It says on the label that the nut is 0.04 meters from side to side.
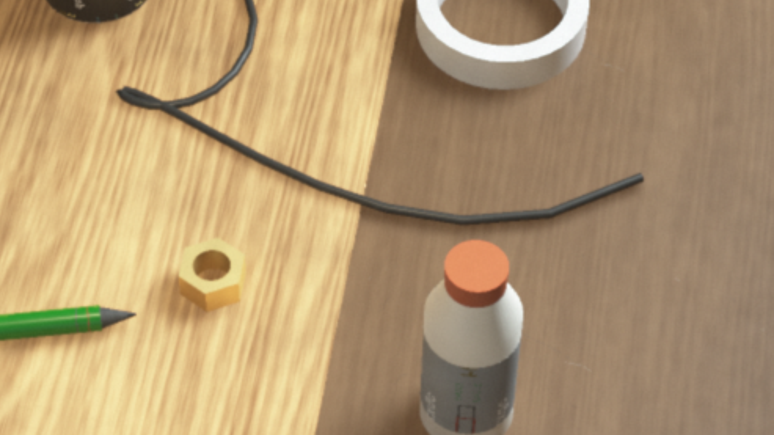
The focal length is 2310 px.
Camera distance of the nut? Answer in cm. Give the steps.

True size = 4.0 cm (as stated)
Edges: (181, 268), (243, 281)
Size in pixels = sqrt((243 - 181)**2 + (281 - 268)**2) = 63 px
Depth = focal length * true size / size in pixels = 2310 * 4.0 / 63 = 146.7 cm
